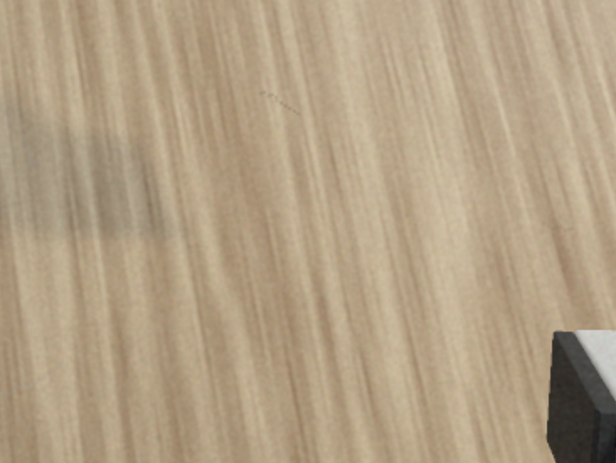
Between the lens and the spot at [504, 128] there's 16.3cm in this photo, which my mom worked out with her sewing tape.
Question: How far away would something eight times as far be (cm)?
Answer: Going by the figure you gave, it's 130.4cm.

